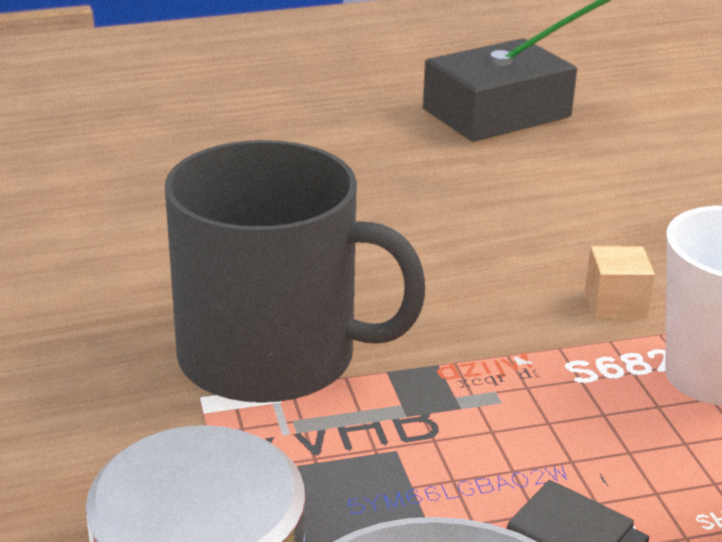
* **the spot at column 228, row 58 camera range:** 94.8 cm
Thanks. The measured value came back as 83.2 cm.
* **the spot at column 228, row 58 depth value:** 83.2 cm
